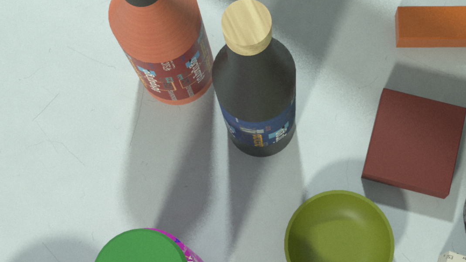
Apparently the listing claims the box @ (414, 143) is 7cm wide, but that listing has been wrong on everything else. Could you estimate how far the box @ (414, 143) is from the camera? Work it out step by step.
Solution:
Real size ~ 7.4 cm
Edges: (371, 133), (457, 154)
Apparent size = sqrt((457 - 371)**2 + (154 - 133)**2) = 89 px
Focal length ~ 780 px
Depth = focal length * real size / apparent size = 780 * 7.4 / 89 = 64.9 cm
